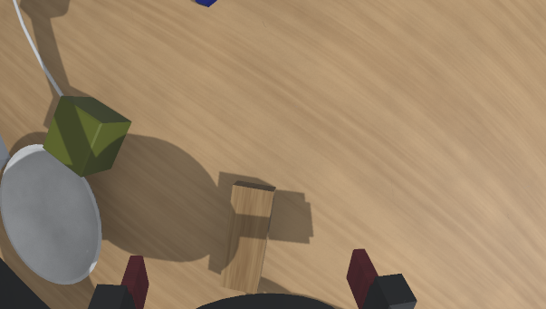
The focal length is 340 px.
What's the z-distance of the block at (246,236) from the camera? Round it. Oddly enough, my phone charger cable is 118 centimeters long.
20 centimeters.
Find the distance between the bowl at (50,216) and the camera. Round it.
23 centimeters.
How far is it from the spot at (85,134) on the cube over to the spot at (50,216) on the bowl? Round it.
10 centimeters.
